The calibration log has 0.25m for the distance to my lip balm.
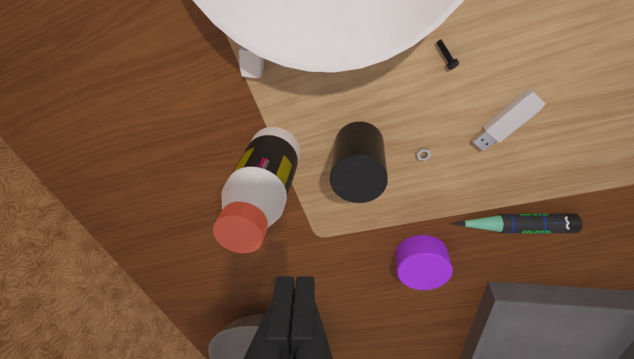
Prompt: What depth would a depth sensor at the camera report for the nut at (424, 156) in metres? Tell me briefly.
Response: It's 0.272m away.

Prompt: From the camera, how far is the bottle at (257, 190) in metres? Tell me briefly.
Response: It's roughly 0.21m from the lens.

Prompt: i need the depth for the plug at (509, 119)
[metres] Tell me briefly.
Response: Maybe 0.241m.

